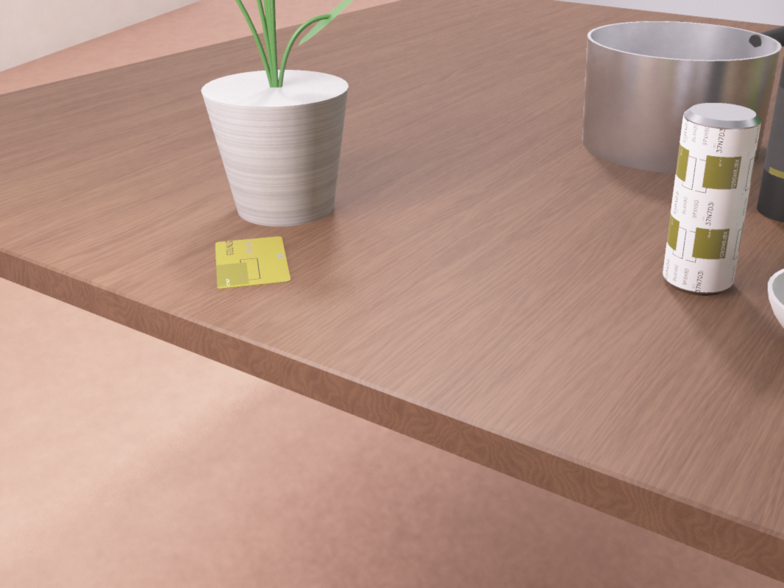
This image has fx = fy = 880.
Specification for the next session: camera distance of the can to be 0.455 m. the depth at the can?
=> About 0.622 m.
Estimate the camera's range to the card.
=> About 0.697 m.
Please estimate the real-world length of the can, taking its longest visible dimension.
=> About 0.138 m.
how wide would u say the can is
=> About 0.052 m.
